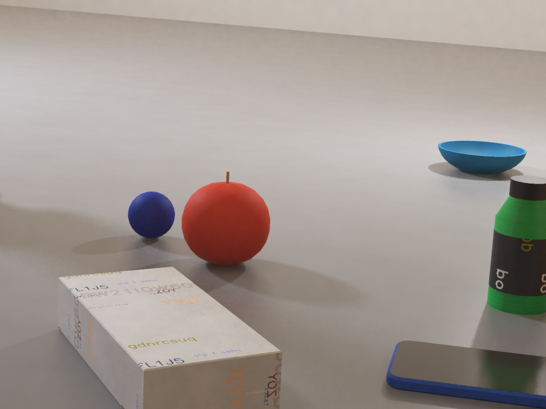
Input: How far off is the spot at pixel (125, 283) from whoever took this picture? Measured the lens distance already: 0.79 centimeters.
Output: I think there's been a mix-up: it looks like 72.1 centimeters, not 0.79 centimeters.
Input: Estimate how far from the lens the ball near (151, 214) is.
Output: 95.4 centimeters
